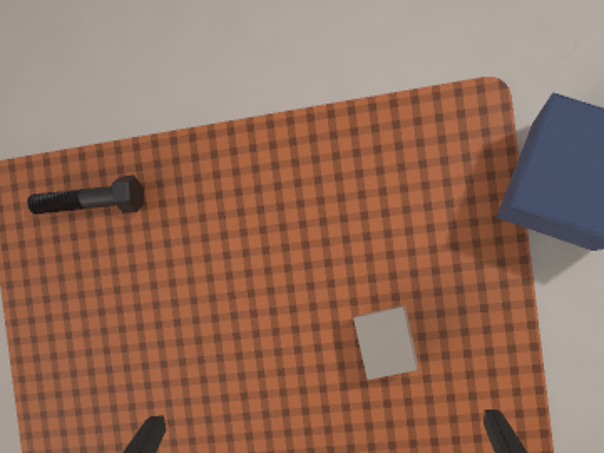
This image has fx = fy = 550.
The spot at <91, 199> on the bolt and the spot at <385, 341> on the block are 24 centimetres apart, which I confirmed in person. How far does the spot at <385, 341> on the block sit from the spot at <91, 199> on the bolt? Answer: Based on your figure, 24 centimetres.
